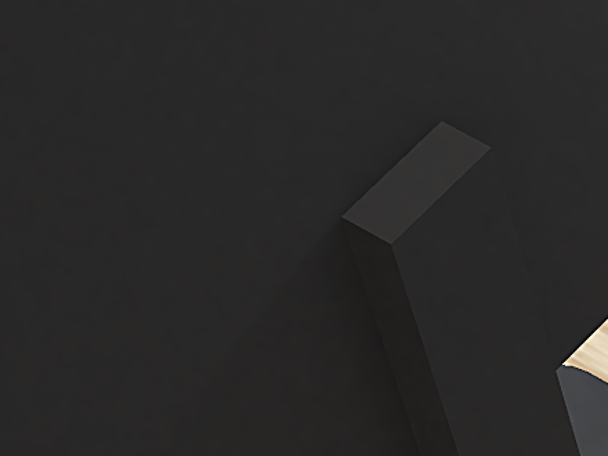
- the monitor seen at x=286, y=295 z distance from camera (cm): 160
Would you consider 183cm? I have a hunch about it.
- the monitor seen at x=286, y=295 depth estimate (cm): 160
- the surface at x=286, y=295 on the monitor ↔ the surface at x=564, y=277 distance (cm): 17
